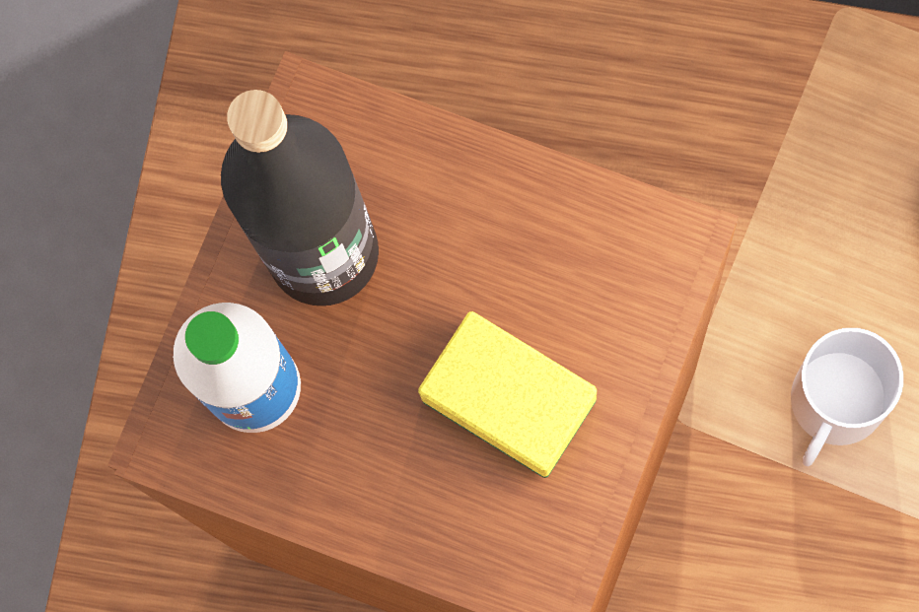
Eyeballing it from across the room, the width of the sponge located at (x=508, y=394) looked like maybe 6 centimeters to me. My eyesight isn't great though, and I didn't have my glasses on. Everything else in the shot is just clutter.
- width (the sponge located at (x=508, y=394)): 7 centimeters
